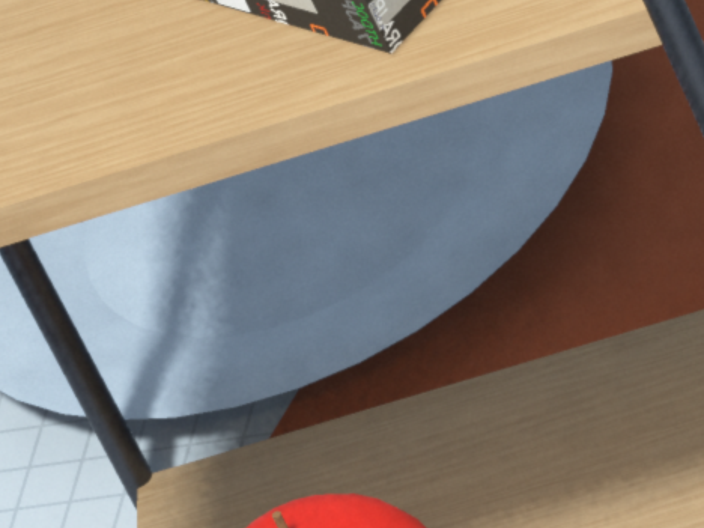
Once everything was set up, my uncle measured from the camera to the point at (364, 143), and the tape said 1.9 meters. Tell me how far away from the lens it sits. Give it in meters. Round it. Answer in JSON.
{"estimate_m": 1.9}

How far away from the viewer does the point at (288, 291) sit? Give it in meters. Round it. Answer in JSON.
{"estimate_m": 1.9}

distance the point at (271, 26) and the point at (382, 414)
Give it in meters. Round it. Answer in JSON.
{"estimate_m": 0.3}

